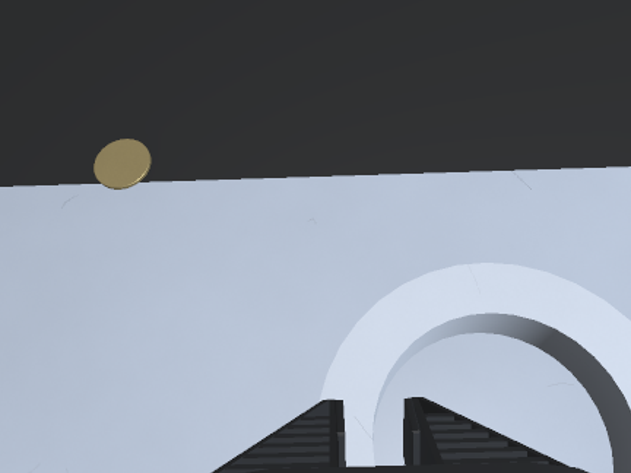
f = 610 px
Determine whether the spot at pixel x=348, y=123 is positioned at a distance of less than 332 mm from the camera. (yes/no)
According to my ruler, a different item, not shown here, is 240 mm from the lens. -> yes
